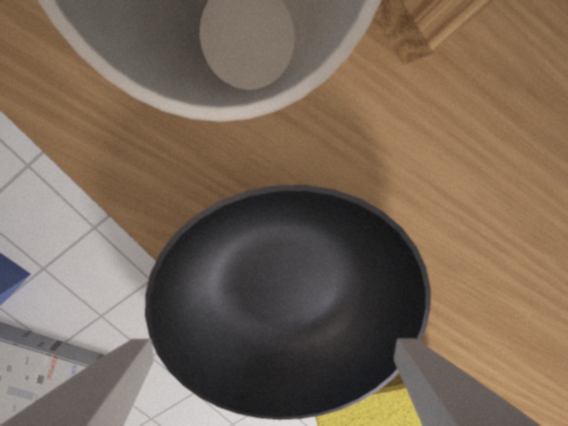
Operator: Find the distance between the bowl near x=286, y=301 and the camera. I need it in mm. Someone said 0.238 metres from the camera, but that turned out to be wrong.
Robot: Around 195 millimeters.
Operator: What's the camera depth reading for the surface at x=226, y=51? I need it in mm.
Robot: Around 142 millimeters.
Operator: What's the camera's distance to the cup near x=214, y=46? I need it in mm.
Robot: Around 141 millimeters.
